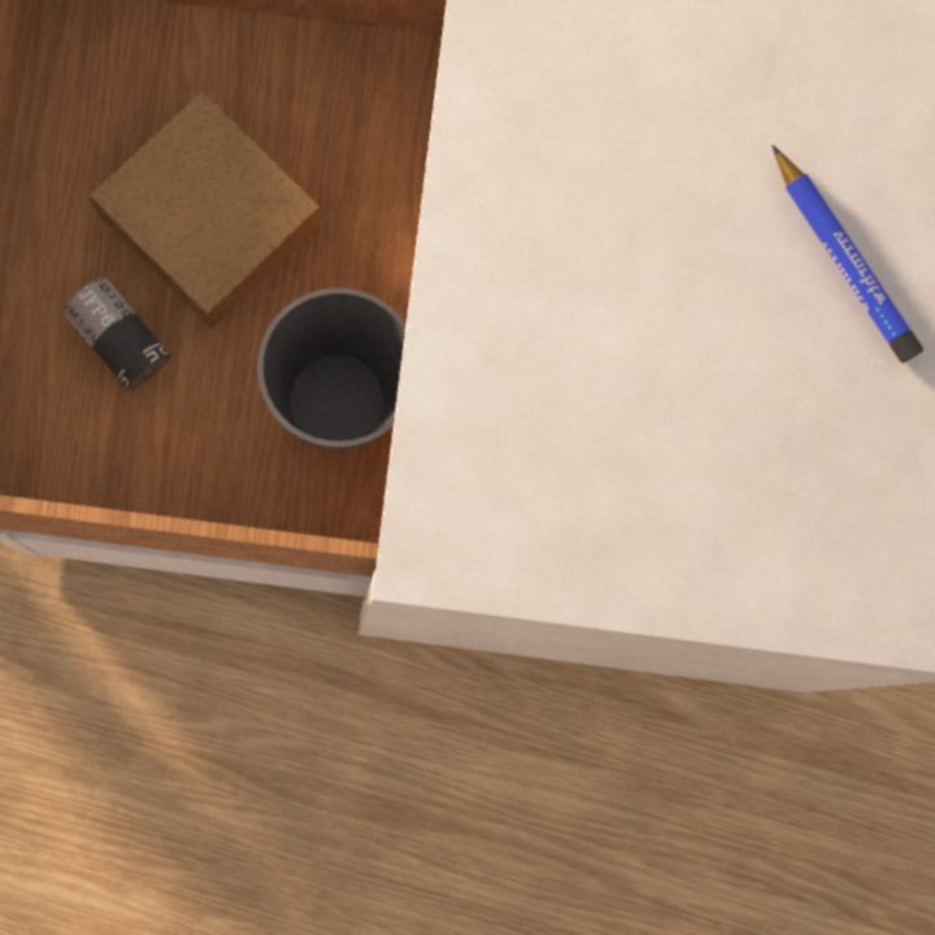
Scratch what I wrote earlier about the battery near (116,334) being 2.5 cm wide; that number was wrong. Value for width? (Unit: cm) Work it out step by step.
Depth ≈ 103.3 cm
Opposite edges: (95, 351), (137, 316)
Size in the image = √((137 - 95)² + (351 - 316)²) = 55 px
Focal length ≈ 1750 px
True size = depth × size in the image / focal length = 103.3 × 55 / 1750 = 3.2 cm
